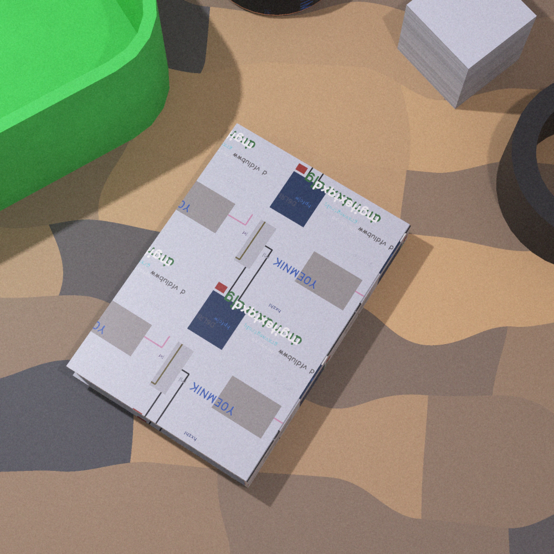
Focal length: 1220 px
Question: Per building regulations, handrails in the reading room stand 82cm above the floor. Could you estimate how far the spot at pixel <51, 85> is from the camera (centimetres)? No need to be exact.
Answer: 73cm

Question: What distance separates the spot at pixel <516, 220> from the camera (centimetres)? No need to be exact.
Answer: 69cm

